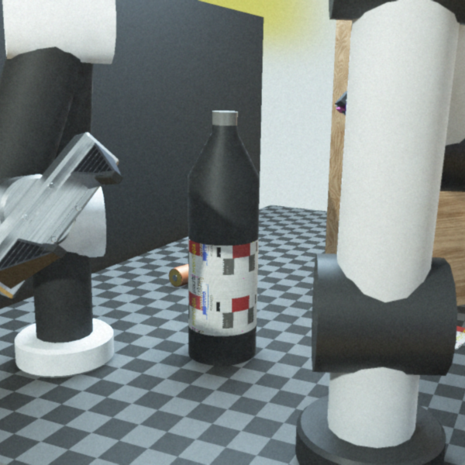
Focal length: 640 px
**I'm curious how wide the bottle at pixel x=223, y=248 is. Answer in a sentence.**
In reality, the bottle at pixel x=223, y=248 is 85 millimetres wide.

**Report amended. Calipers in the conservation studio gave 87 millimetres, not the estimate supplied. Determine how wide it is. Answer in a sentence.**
Measured across, the bottle at pixel x=223, y=248 comes to 87 millimetres.

